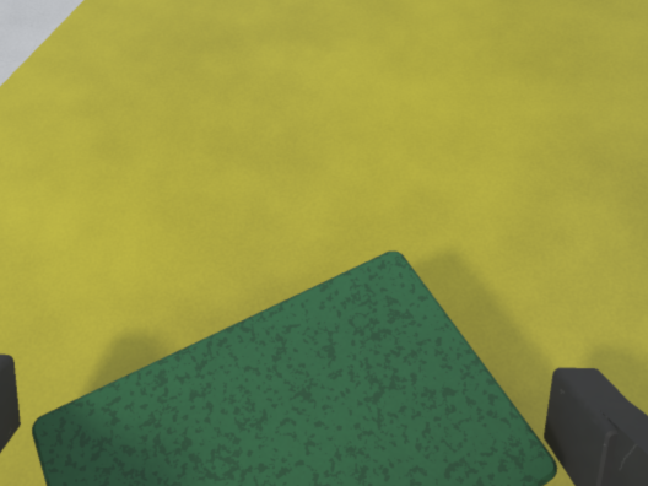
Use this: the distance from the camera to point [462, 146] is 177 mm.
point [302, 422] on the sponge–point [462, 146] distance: 100 mm.
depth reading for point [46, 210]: 164 mm.
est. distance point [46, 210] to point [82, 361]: 46 mm.
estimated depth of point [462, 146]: 177 mm.
